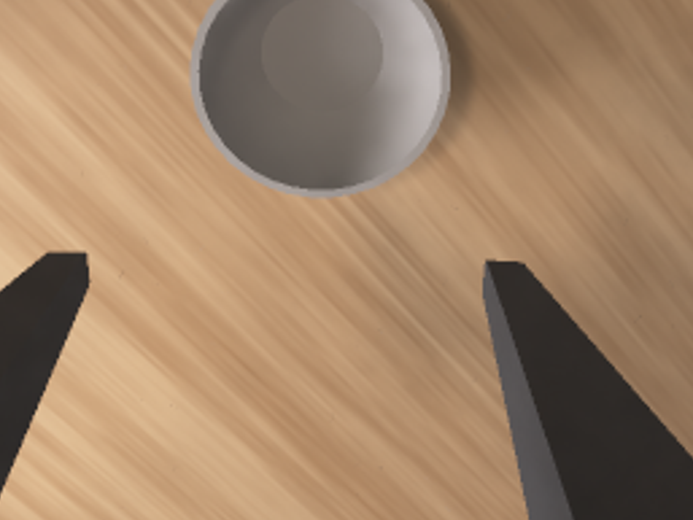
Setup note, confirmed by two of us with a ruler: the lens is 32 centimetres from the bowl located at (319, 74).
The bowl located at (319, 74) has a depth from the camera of 32 centimetres.
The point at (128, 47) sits 31.9 centimetres from the camera.
